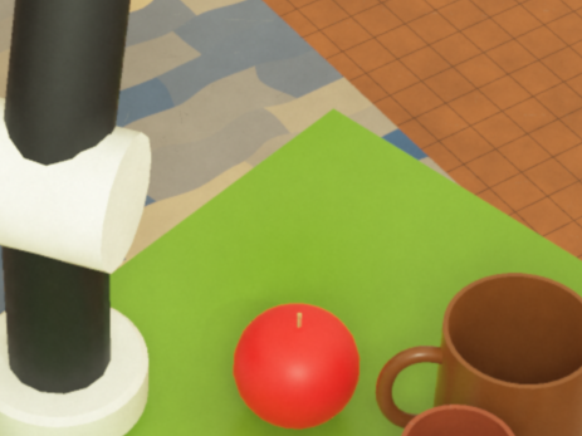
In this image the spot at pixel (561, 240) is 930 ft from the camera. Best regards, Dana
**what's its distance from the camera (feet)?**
930 ft can't be right. It looks like about 9.4 ft.

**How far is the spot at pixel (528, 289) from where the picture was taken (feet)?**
~5.1 ft

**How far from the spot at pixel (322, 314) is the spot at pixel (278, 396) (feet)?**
~0.2 ft

